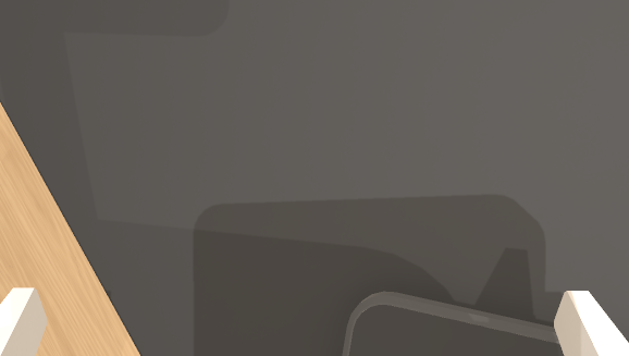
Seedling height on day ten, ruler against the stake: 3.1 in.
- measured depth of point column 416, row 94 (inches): 6.5
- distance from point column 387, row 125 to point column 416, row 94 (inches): 0.4
